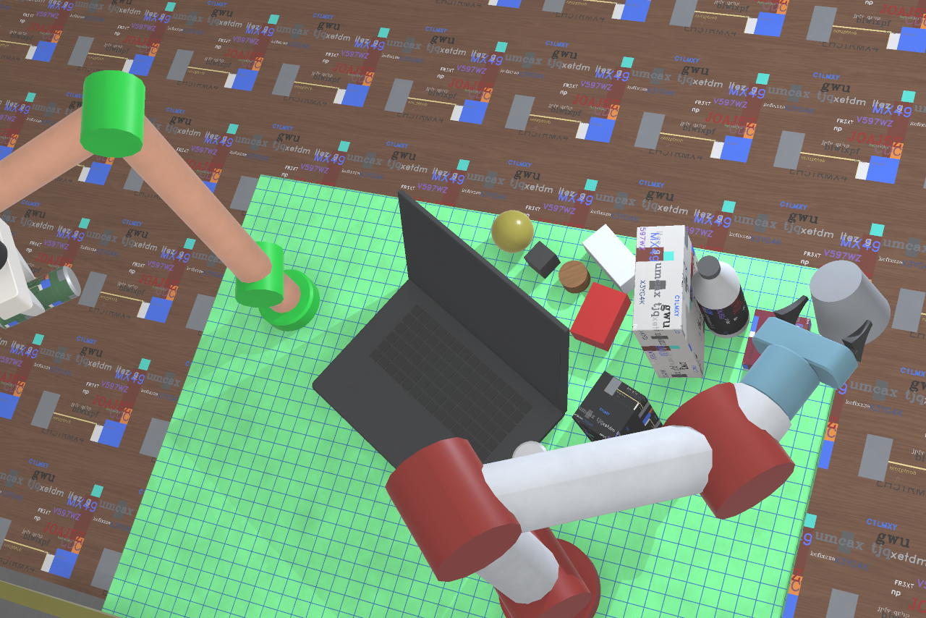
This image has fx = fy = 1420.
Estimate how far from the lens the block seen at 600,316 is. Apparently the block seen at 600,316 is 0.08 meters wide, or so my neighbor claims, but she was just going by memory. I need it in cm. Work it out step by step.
Physical size ≈ 6.5 cm
Opposite edges: (580, 307), (620, 325)
Size in the image = √((620 - 580)² + (325 - 307)²) = 44 px
Depth = focal length · physical size / size in the image = 1420 · 6.5 / 44 = 209.8 cm
